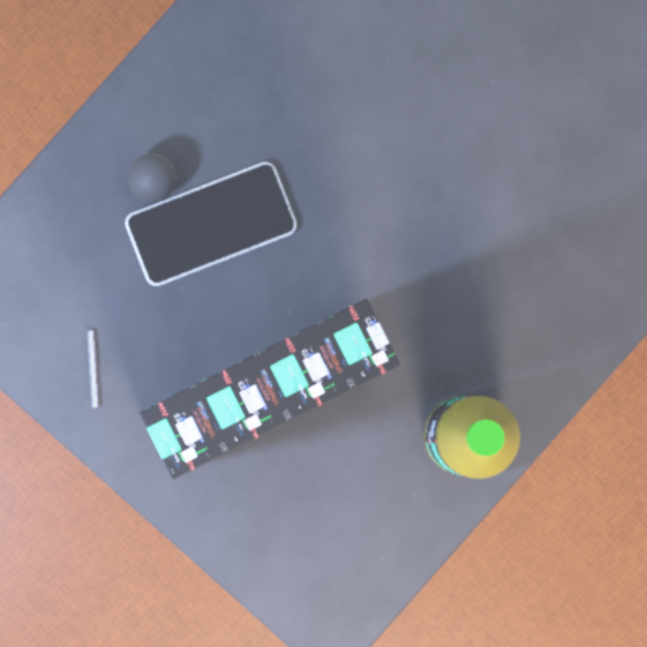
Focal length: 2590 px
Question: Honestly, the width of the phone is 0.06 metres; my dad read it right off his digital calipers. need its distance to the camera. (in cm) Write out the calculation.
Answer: Real size ≈ 6.0 cm, as given
Edges: (197, 187), (224, 259)
Size in pixels = √((224 − 197)² + (259 − 187)²) = 77 px
Distance = focal length × real size ÷ size in pixels = 2590 × 6.0 ÷ 77 = 201.8 cm
